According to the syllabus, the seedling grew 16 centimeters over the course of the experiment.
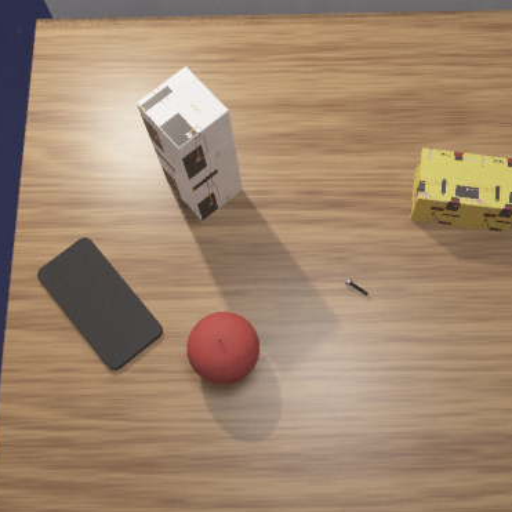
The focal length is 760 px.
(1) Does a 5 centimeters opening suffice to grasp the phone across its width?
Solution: No.
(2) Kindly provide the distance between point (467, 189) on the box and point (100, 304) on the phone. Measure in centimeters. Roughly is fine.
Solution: 45
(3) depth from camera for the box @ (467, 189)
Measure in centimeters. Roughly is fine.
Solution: 89
